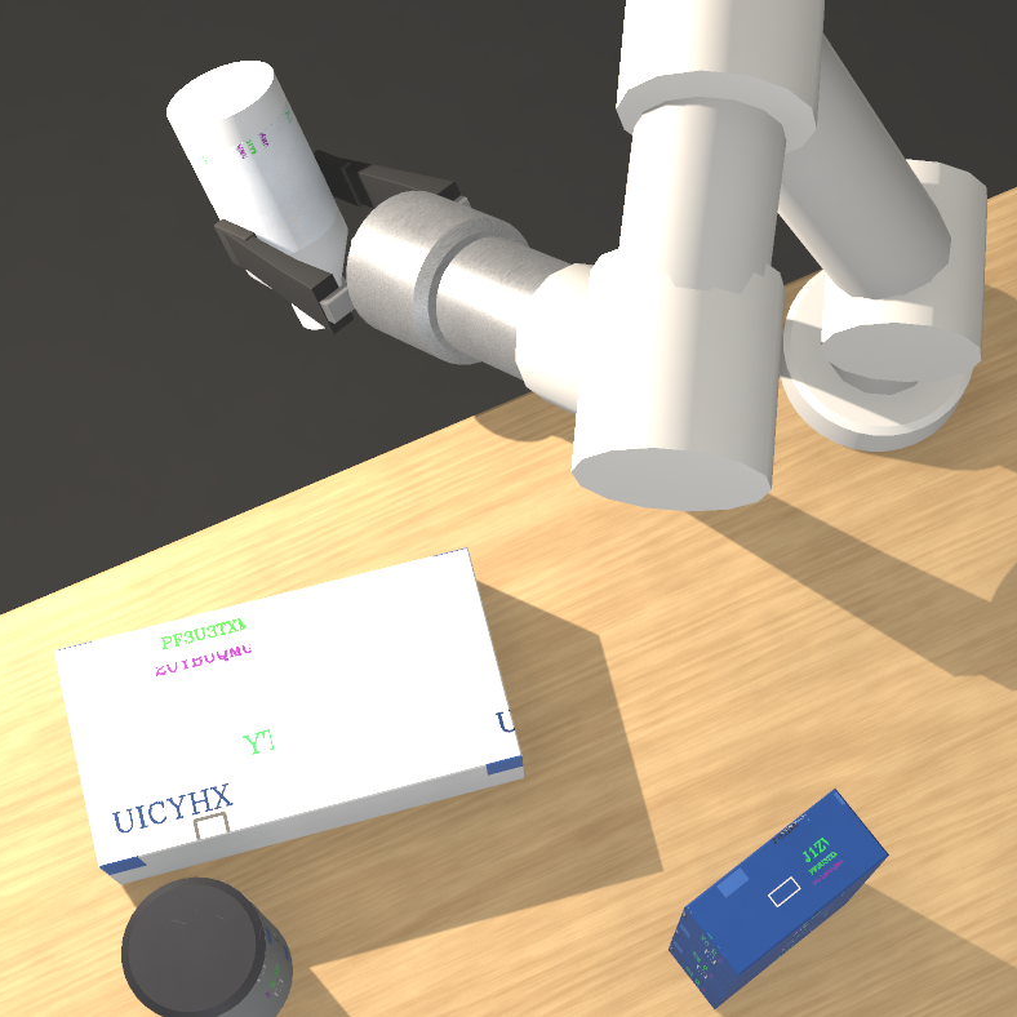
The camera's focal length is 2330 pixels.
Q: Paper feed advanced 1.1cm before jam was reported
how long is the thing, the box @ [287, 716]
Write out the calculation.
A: Distance from the camera: about 116.5 cm
Edges: (79, 769), (497, 664)
Span in pixels = sqrt((497 - 79)^2 + (769 - 664)^2) = 431 px
Actual span = distance from the camera * span in pixels / focal length = 116.5 * 431 / 2330 = 21.6 cm
